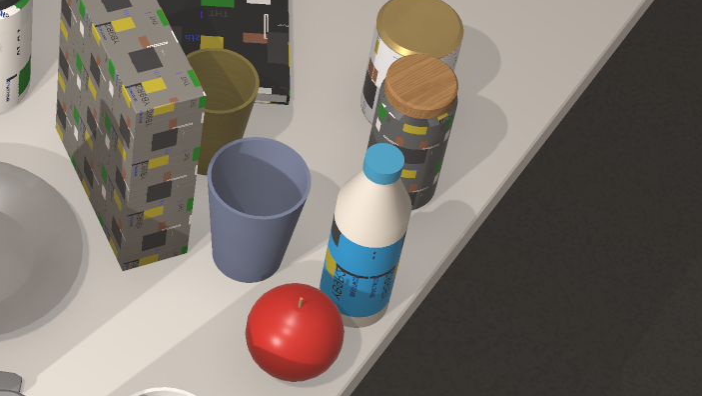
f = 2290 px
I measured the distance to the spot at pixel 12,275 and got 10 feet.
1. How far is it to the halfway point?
5 feet
